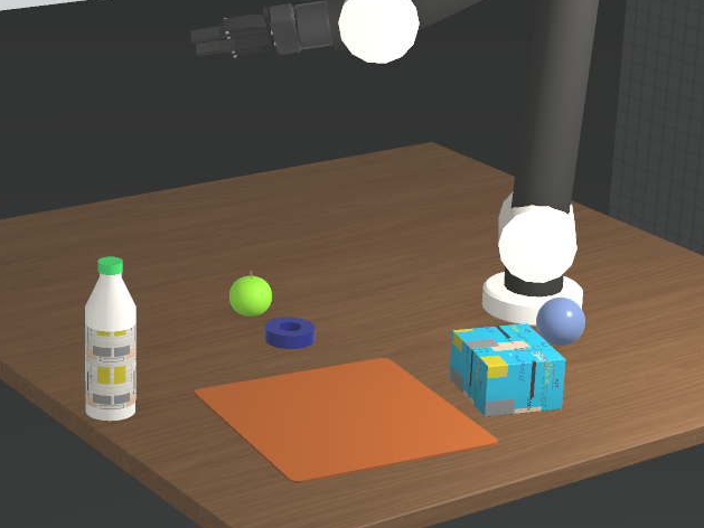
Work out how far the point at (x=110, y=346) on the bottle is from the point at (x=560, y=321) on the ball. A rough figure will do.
Estimated: 2 ft.
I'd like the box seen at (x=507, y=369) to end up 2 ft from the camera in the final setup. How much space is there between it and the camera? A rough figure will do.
9 ft, roughly.
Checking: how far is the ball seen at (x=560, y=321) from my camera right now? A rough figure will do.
Approximately 10 ft.
